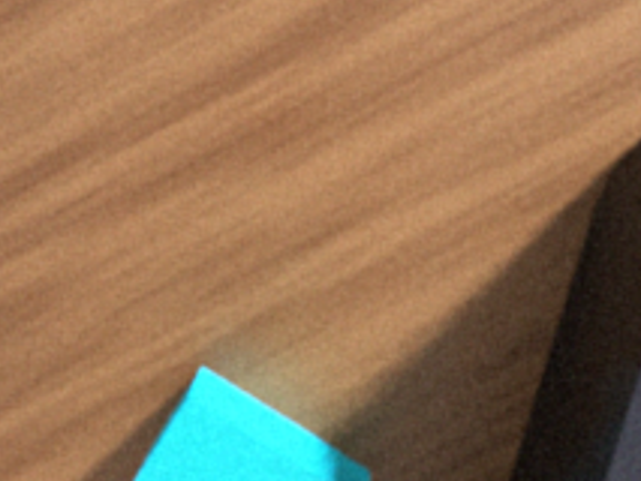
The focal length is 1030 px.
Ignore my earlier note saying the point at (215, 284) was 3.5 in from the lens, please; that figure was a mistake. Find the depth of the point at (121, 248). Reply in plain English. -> The point at (121, 248) has a depth from the camera of 9.5 in.
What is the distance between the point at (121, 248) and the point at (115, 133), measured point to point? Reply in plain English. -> The distance from the point at (121, 248) to the point at (115, 133) is 1 in.
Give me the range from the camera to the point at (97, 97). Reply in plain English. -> The point at (97, 97) is at a depth of 9.2 in.
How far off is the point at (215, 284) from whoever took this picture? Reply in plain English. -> Along the camera's viewing axis, the point at (215, 284) is 9.5 in out.
